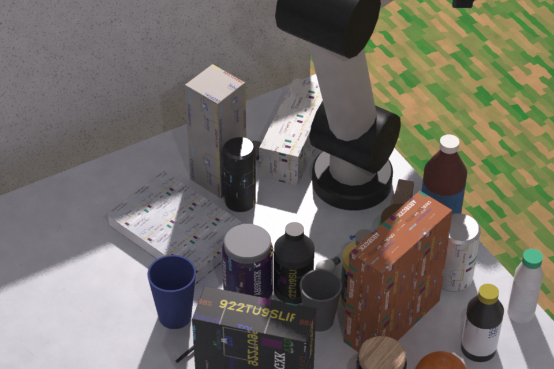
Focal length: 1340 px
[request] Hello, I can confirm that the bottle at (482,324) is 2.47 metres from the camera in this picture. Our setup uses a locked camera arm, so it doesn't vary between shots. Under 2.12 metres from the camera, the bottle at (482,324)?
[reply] No
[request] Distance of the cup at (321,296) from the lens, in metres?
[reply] Along the camera's viewing axis, the cup at (321,296) is 2.61 metres out.
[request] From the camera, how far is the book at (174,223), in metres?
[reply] Measured from the camera, the book at (174,223) is 2.75 metres away.
